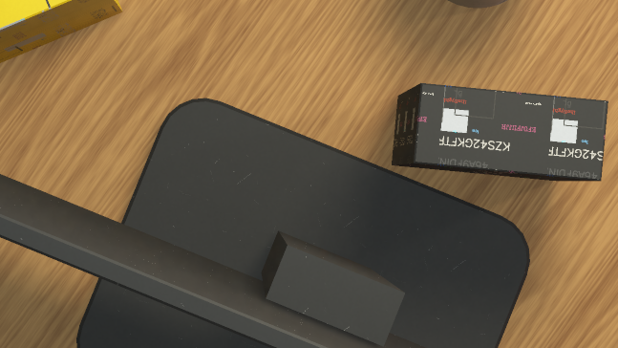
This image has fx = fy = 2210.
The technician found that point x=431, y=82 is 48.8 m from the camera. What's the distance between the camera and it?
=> 48.8 m can't be right. It looks like about 48.8 inches.
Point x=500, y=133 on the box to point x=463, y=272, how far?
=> 6.7 inches
